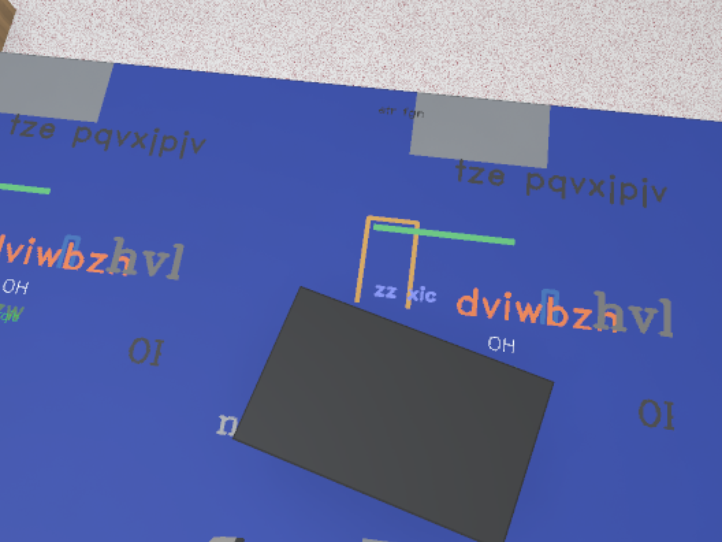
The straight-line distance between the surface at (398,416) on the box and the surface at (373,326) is 3.5 cm.
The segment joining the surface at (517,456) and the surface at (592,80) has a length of 133.1 cm.
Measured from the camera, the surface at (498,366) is 22.4 cm away.
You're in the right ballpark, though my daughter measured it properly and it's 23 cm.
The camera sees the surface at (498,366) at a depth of 23 cm.
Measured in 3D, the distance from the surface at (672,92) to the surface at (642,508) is 135 cm.
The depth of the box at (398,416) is 22.6 cm.
